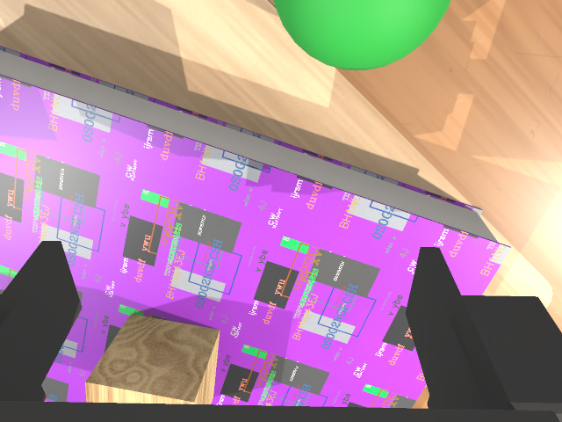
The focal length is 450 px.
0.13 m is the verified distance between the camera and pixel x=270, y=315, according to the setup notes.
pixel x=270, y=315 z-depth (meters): 0.13
